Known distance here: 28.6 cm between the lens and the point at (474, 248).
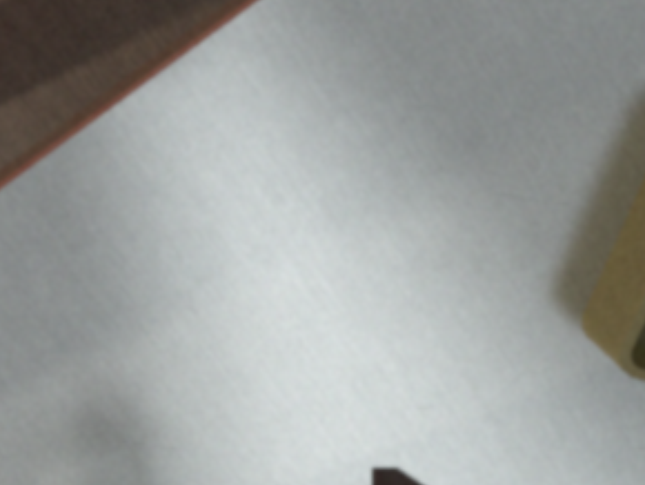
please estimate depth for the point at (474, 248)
The point at (474, 248) sits 28.6 cm from the camera.
